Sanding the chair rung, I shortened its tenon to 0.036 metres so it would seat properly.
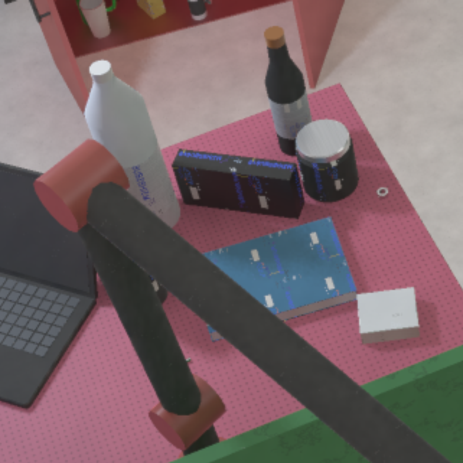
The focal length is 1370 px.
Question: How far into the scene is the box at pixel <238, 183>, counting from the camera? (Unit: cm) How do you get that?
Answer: Actual size ≈ 20.0 cm
Edges: (175, 175), (302, 191)
Apparent size = sqrt((302 - 175)^2 + (191 - 175)^2) = 128 px
Distance from the camera = focal length * actual size / apparent size = 1370 * 20.0 / 128 = 214.1 cm
